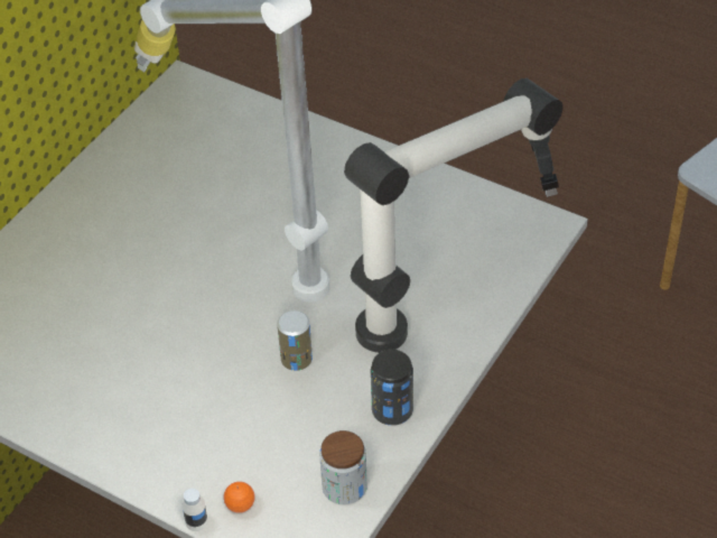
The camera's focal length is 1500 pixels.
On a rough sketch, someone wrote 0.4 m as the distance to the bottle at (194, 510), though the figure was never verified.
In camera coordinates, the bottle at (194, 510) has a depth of 2.8 m.
